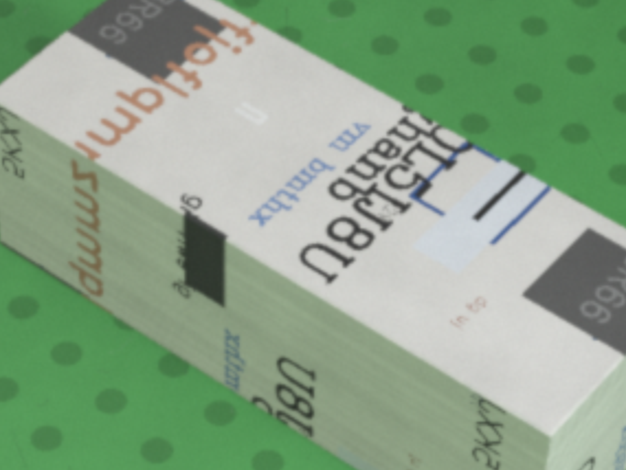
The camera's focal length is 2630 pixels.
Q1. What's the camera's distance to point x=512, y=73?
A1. 36.2 inches

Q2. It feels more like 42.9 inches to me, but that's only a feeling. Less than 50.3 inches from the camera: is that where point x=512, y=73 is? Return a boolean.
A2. true

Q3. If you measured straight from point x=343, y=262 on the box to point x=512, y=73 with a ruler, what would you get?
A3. 7 inches

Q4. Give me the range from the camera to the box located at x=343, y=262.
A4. 30.1 inches

